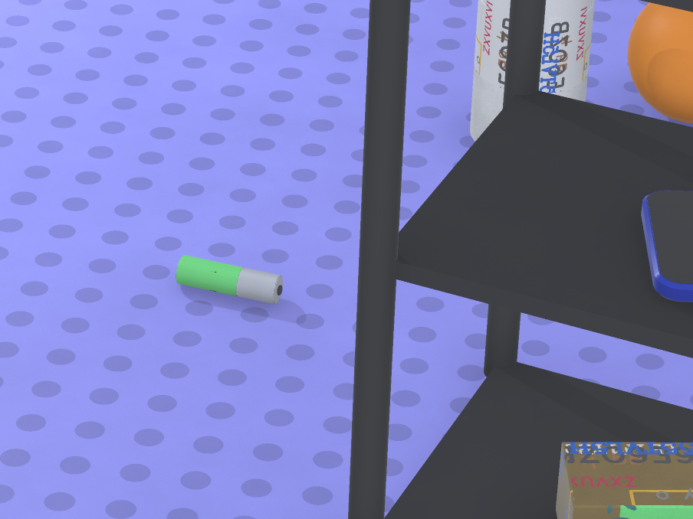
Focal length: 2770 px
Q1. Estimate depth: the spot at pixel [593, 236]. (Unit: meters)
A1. About 1.098 meters.

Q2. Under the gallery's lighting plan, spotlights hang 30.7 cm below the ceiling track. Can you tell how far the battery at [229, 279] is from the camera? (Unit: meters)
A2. About 1.32 meters.

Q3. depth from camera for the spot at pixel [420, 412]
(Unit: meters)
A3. About 1.252 meters.

